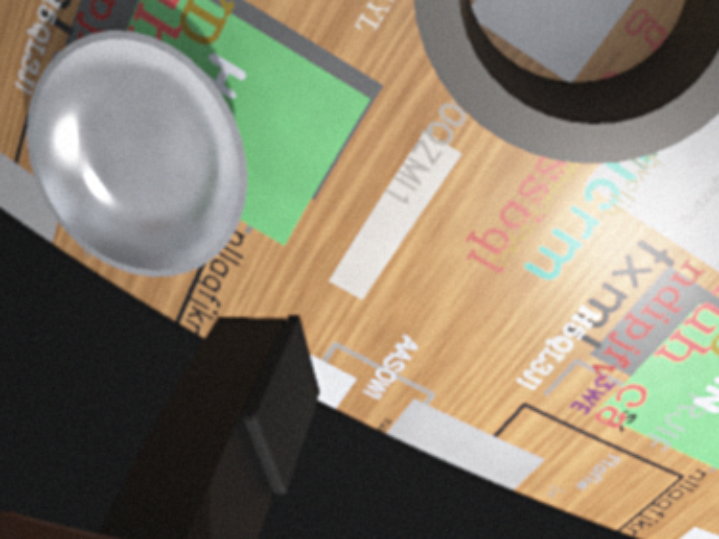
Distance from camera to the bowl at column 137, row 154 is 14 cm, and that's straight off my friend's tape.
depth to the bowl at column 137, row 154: 14 cm
